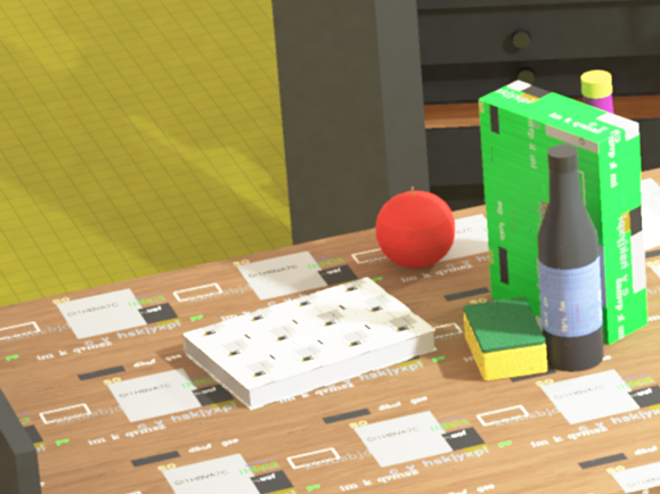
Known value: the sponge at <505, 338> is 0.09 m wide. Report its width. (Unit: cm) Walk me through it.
Physical size = 9.0 cm (from the question)
There's nothing to calculate: the width is 9.0 cm.
